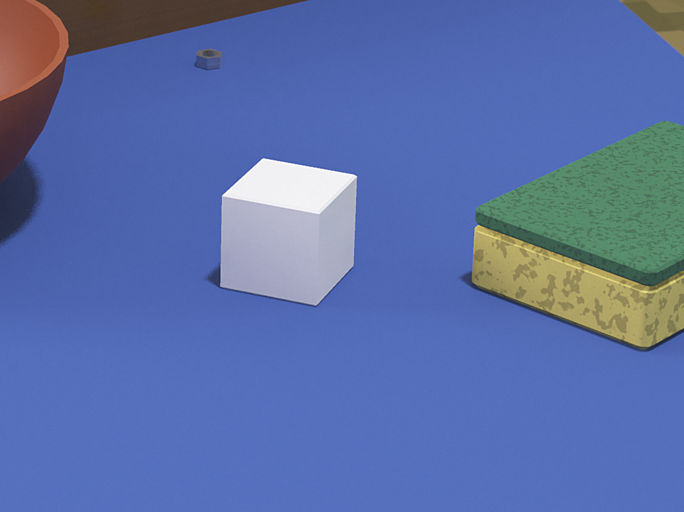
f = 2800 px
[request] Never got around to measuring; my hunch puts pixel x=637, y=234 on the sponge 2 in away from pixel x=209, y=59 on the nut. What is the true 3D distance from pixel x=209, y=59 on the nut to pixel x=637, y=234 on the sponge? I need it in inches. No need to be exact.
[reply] 10 in.
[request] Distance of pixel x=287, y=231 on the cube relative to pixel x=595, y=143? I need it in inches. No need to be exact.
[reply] 7 in.
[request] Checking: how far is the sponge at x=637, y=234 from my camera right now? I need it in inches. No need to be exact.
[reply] 36 in.
